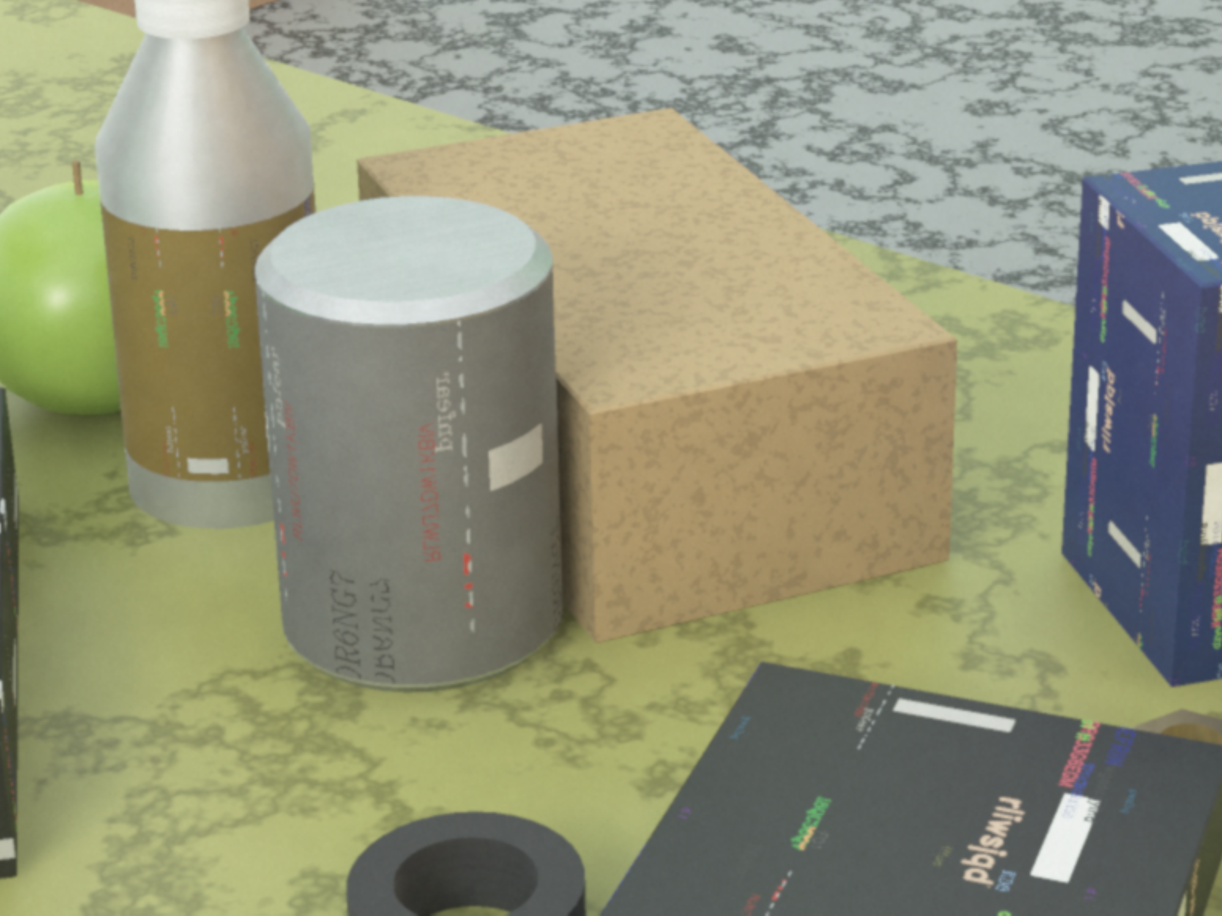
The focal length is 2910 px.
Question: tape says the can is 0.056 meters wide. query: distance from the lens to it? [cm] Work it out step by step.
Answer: Physical size ≈ 5.6 cm, as given
Edges: (268, 448), (557, 440)
Size in the image = sqrt((557 - 268)^2 + (448 - 440)^2) = 289 px
Distance = focal length * physical size / size in the image = 2910 * 5.6 / 289 = 56.4 cm
